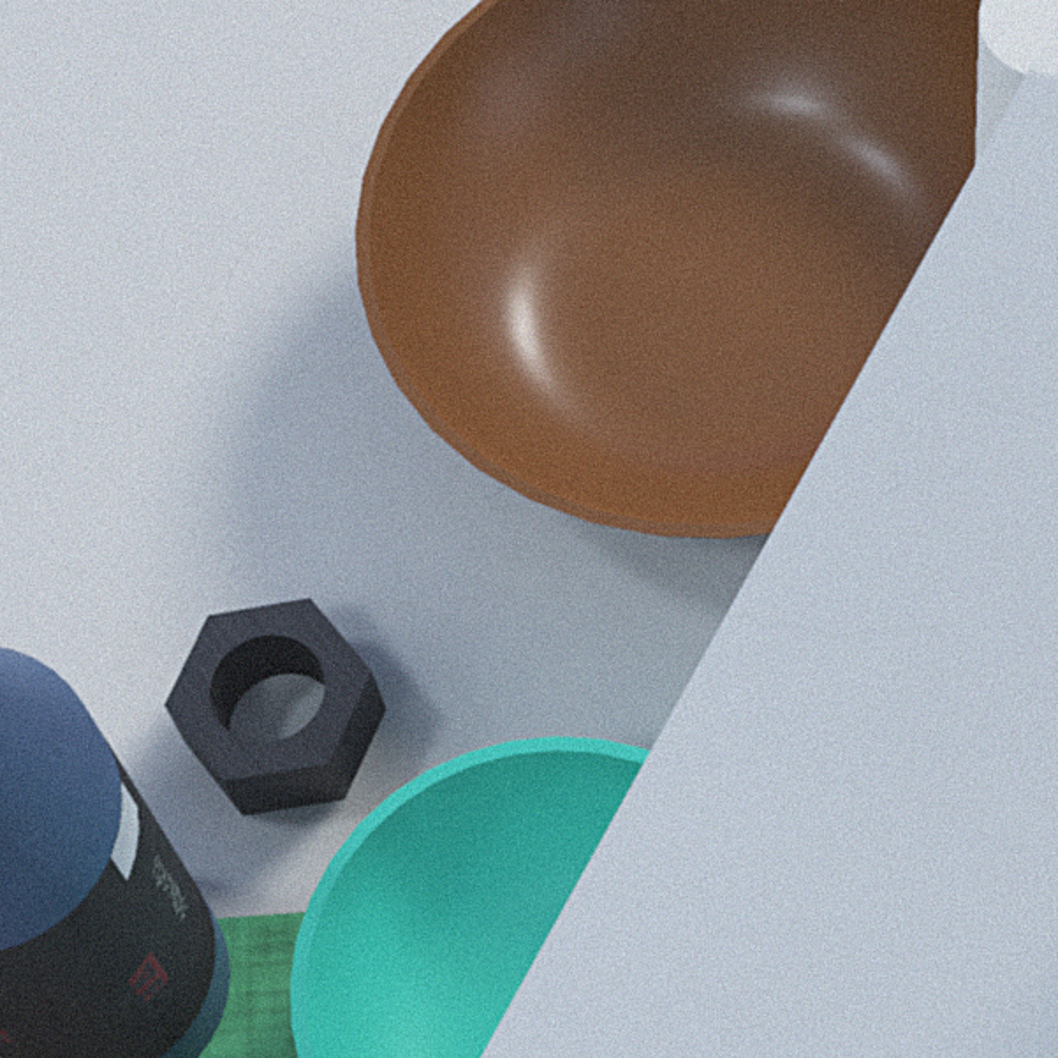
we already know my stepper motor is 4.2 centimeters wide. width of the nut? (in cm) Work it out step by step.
Distance ≈ 62.7 cm
Opposite edges: (203, 764), (351, 647)
Size in the image = √((351 - 203)² + (764 - 647)²) = 189 px
Focal length ≈ 3010 px
True size = distance · size in the image / focal length = 62.7 · 189 / 3010 = 3.9 cm
